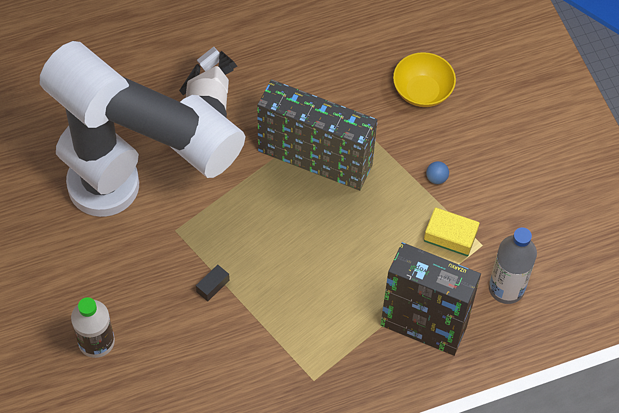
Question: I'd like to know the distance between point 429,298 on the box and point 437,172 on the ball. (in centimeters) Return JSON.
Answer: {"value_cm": 36}

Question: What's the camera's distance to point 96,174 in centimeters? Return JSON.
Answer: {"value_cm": 266}

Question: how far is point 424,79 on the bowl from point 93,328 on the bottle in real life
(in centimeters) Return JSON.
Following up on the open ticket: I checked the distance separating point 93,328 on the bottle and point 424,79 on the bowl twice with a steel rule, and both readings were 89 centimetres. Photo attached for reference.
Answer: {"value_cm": 89}

